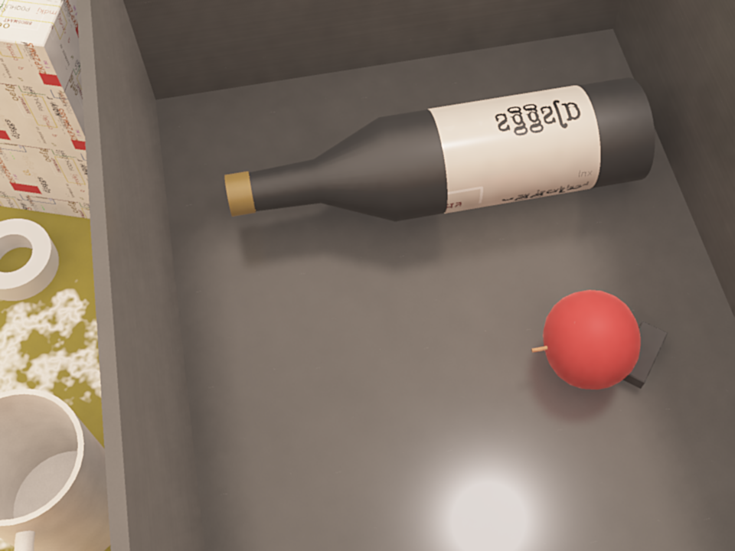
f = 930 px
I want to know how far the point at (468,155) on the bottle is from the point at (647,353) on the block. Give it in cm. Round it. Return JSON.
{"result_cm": 18}
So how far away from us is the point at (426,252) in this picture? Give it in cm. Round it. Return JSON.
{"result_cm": 68}
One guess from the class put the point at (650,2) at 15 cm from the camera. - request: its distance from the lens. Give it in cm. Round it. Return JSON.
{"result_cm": 70}
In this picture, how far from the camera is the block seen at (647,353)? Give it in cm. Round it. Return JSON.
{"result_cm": 63}
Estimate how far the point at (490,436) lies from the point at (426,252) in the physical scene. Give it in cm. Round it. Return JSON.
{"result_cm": 15}
